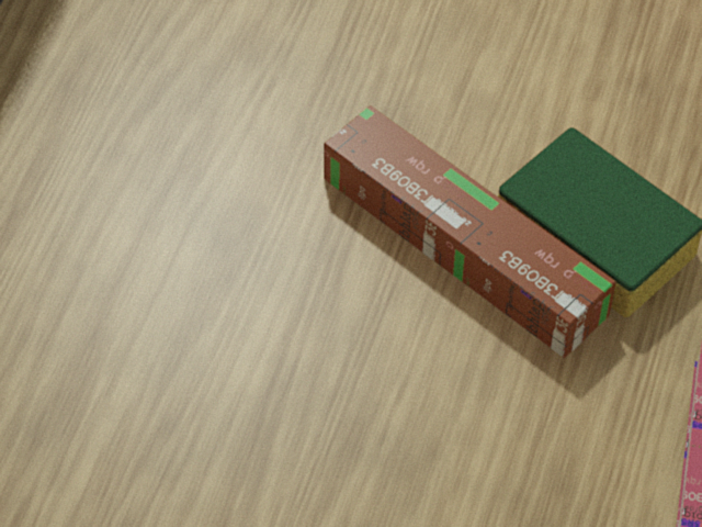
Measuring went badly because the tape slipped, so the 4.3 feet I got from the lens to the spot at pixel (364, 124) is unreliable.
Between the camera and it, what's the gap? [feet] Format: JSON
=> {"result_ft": 4.5}
